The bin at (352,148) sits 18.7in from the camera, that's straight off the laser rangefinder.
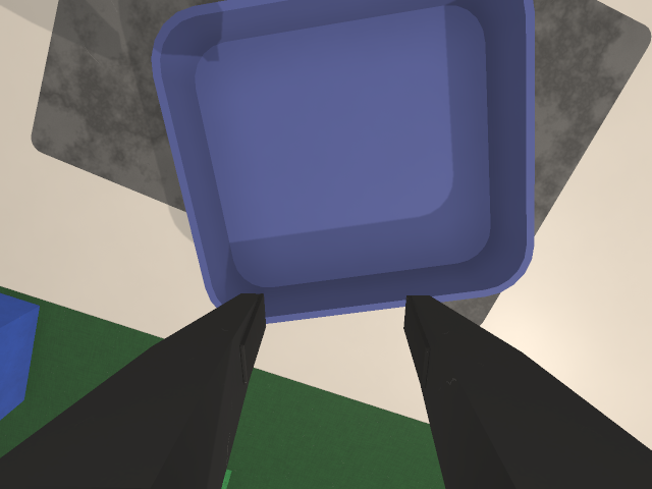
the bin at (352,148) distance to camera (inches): 18.7
